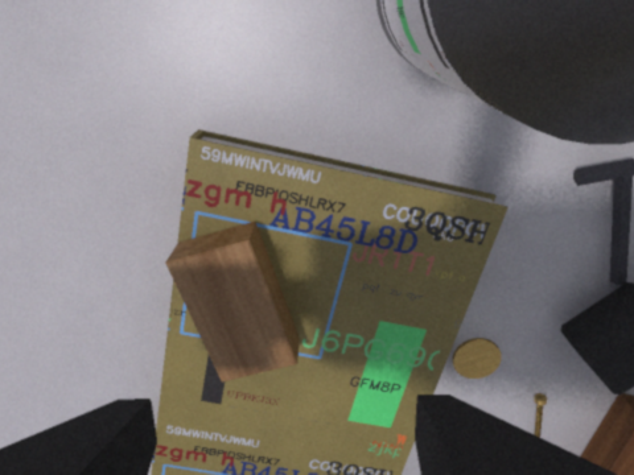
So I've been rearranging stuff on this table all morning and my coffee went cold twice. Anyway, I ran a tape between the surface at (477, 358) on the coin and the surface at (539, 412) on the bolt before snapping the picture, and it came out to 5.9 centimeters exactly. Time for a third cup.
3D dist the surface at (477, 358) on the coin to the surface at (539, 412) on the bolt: 5.9 centimeters
